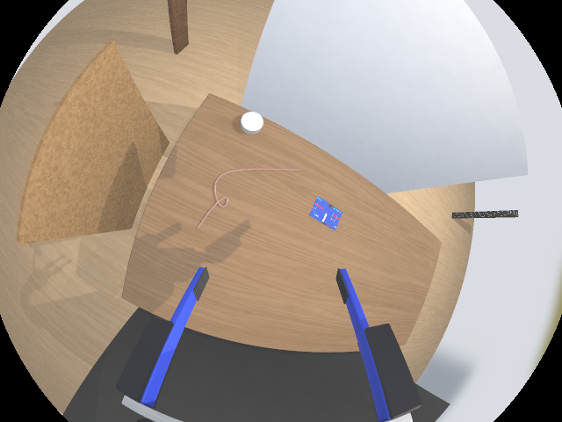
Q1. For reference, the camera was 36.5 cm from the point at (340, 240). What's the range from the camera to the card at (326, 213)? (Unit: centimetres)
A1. 35.5 centimetres.

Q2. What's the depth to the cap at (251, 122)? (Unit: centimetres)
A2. 30.1 centimetres.

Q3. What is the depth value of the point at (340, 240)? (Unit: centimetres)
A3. 36.5 centimetres.

